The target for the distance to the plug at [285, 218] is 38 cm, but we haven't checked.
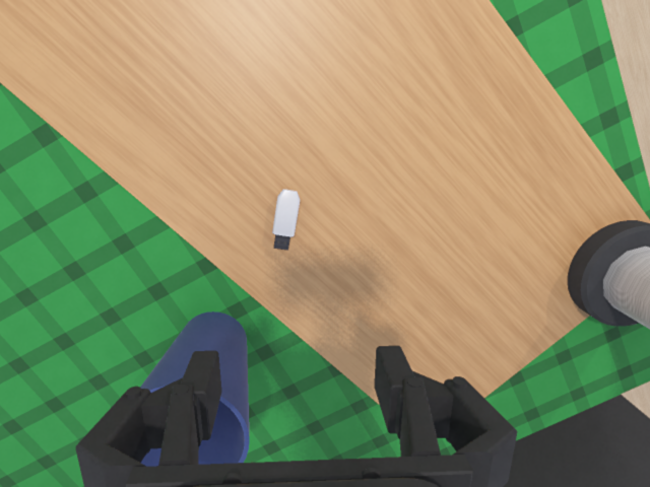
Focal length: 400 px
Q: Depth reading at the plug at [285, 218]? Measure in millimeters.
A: 311 millimetres.
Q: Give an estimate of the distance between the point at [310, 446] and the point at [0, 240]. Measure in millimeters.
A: 323 millimetres
